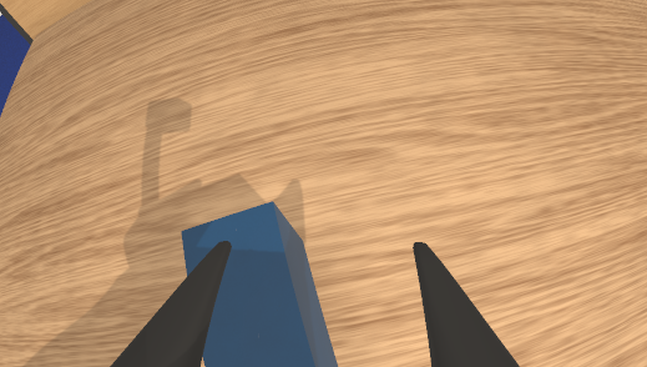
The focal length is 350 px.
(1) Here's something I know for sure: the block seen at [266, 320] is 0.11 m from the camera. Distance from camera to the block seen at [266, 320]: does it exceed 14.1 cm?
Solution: No
